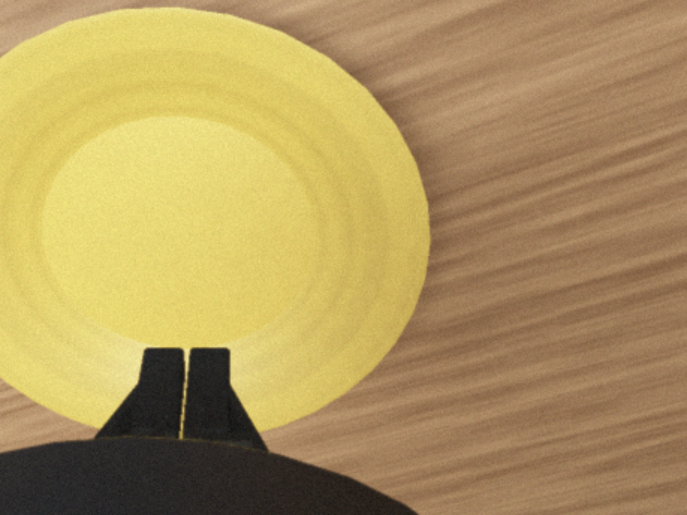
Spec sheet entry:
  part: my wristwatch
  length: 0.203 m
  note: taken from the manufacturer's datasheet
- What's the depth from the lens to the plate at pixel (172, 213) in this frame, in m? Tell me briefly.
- 0.269 m or so.
